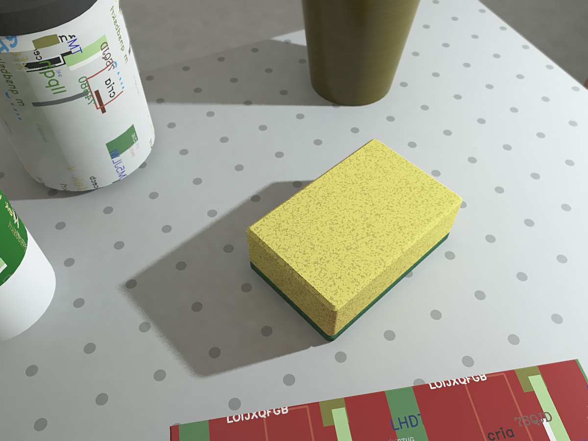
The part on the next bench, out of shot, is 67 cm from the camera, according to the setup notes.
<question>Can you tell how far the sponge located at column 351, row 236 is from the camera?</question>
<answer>Roughly 27.4 cm from the viewpoint.</answer>
